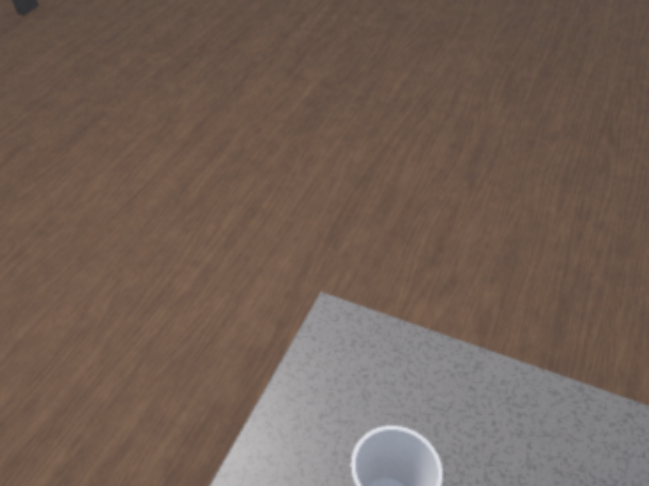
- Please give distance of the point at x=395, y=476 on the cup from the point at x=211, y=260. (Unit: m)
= 1.205
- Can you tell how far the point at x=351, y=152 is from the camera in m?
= 1.994
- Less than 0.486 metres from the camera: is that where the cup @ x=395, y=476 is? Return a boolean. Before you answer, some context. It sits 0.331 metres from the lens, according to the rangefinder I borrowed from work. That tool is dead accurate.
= True
